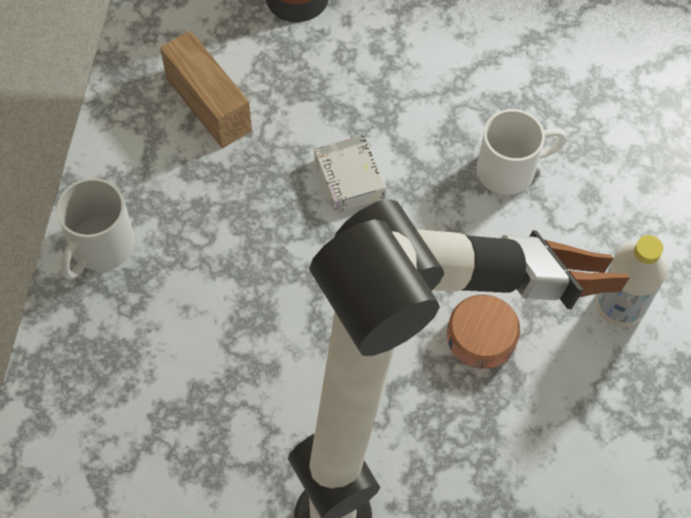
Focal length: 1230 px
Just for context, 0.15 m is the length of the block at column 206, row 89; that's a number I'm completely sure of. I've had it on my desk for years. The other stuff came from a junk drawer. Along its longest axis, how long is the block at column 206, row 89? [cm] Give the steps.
Real span ≈ 15.0 cm (given)
There's nothing to calculate: the length is 15.0 cm.
